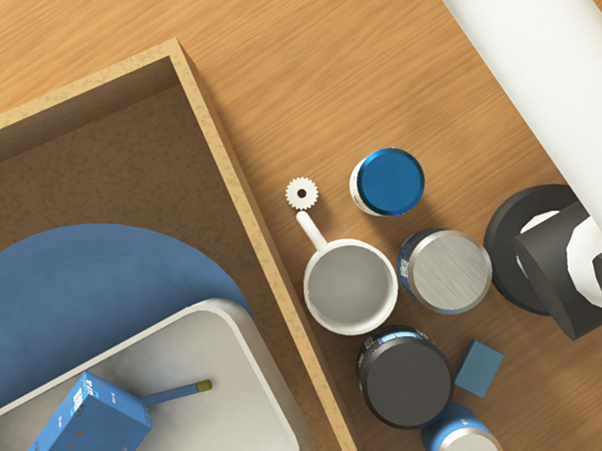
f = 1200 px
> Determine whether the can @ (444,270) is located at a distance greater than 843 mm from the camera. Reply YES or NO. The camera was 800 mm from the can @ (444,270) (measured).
NO.
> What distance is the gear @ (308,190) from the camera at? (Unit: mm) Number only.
891
